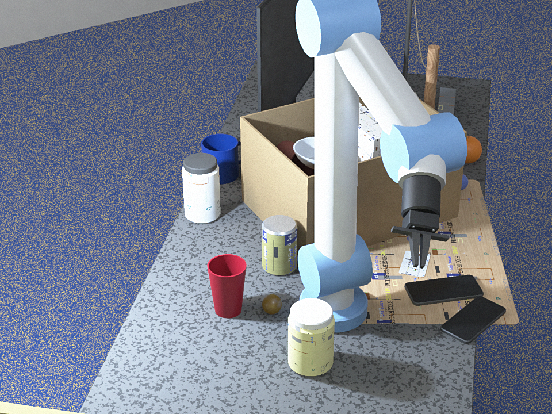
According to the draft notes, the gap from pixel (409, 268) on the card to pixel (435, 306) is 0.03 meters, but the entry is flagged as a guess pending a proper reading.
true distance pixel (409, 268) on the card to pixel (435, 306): 0.14 meters
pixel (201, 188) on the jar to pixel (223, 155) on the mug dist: 0.18 meters
